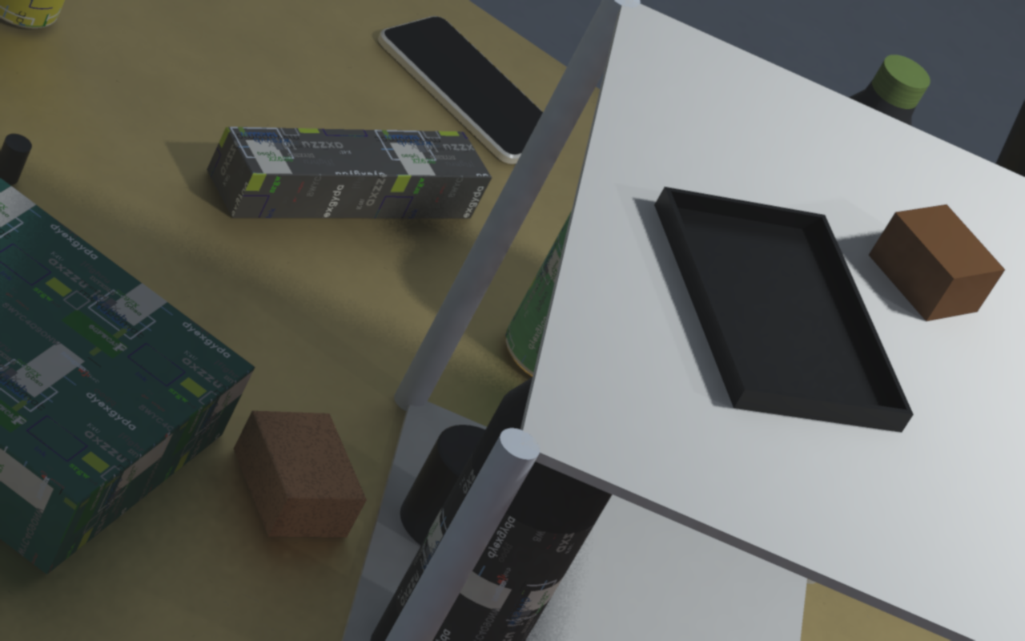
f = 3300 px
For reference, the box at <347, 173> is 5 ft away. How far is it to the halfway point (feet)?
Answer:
2.5
